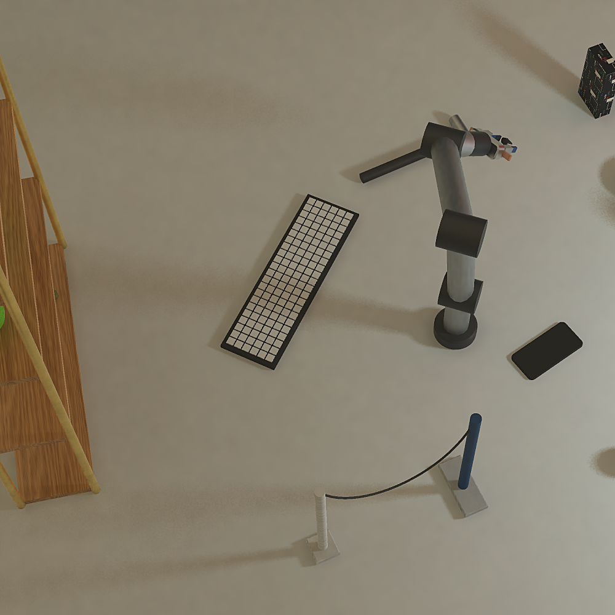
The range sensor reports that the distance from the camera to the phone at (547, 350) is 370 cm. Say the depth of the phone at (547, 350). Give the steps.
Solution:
Distance from the camera = 370.0 cm (from the question)
No estimate is needed, so the answer is 370.0 cm.
